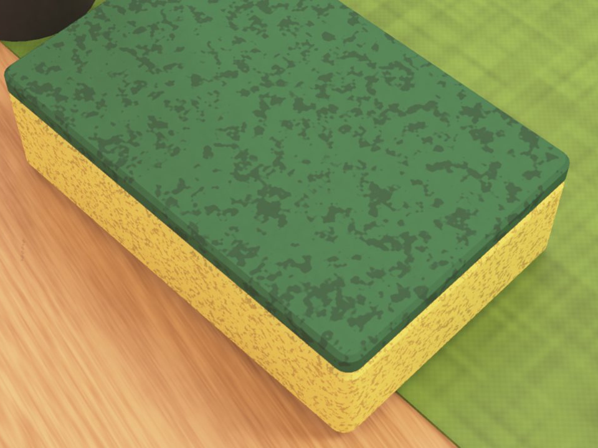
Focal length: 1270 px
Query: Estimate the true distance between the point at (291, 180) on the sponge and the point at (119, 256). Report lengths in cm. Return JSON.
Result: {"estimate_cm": 5.2}
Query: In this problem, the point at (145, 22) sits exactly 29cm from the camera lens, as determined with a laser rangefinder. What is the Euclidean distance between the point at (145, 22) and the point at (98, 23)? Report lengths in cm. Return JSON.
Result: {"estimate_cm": 1.1}
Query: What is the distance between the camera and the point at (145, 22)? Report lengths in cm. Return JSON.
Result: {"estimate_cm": 29}
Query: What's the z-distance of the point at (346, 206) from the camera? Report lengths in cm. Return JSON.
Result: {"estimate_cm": 26}
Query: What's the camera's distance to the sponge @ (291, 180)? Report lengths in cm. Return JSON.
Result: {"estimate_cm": 26.3}
